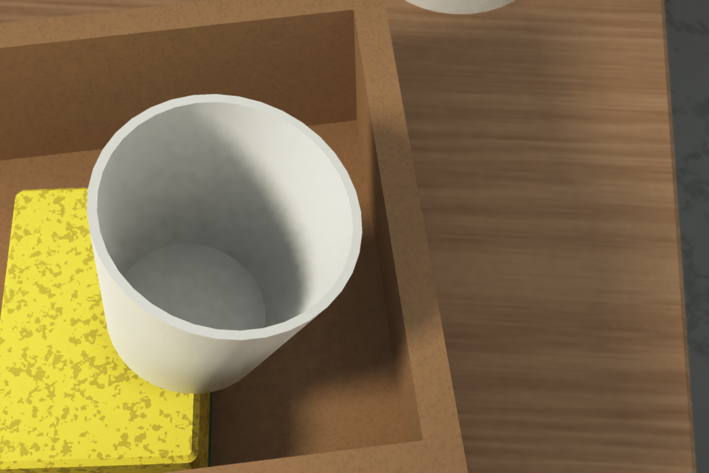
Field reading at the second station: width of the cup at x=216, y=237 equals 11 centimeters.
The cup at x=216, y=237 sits 57.1 centimeters from the camera.
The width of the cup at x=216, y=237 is 11 centimeters.
